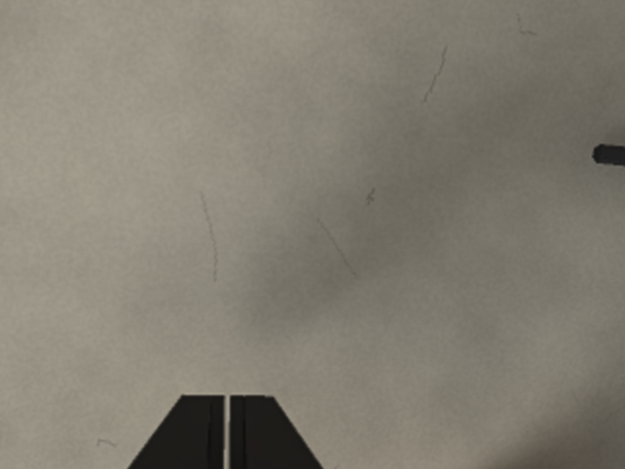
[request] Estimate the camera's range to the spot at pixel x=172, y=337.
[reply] That's 14 centimeters.
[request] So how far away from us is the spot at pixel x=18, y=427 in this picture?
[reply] Roughly 13.7 centimeters from the viewpoint.
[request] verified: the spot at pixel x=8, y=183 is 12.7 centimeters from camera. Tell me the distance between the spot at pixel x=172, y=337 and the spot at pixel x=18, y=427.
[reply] 3.5 centimeters
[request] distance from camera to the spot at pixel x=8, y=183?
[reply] It's 12.7 centimeters away.
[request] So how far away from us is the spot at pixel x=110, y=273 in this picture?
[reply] Depth: 13.5 centimeters.
